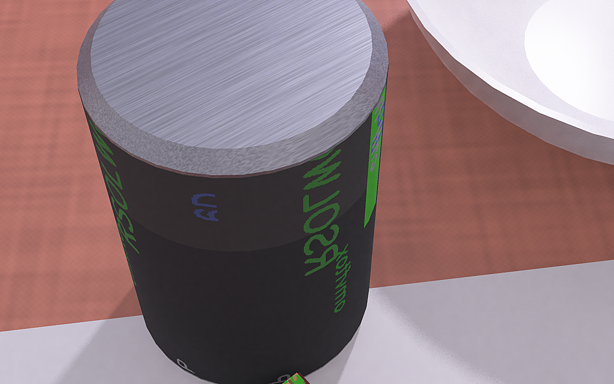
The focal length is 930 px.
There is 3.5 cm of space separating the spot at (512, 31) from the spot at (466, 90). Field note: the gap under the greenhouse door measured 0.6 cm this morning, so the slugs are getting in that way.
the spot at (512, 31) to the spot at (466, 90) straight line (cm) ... 3.5
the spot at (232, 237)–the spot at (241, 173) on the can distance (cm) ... 2.3
